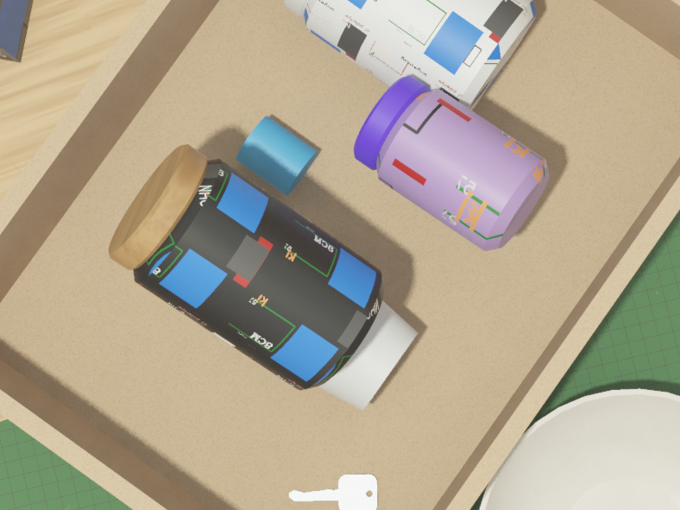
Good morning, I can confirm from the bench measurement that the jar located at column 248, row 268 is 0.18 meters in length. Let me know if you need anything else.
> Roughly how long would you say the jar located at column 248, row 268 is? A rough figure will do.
0.18 meters
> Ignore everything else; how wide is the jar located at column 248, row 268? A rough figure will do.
0.1 meters
